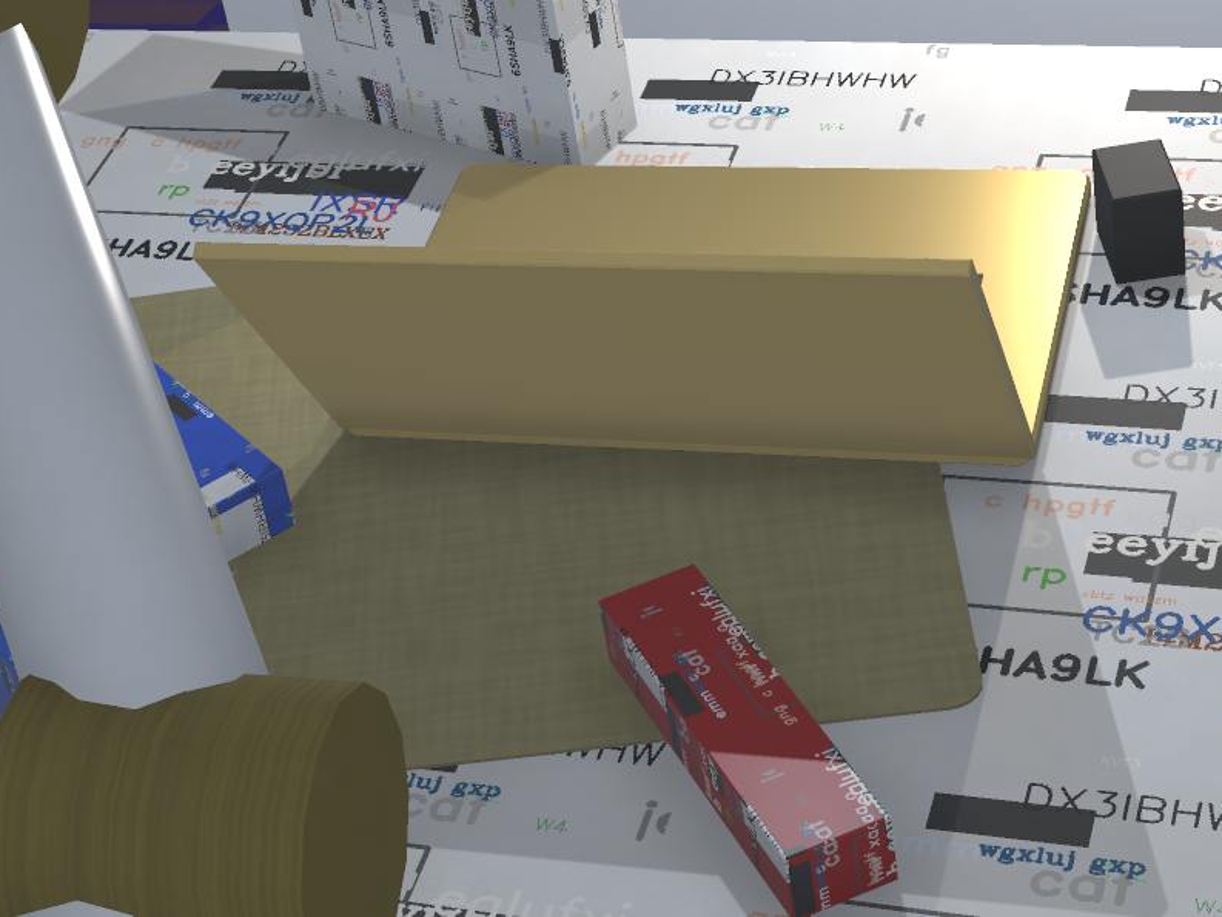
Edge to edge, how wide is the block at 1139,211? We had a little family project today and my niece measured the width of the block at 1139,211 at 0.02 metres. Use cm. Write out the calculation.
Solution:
Actual size = 2.0 cm (from the question)
So the width is 2.0 cm.
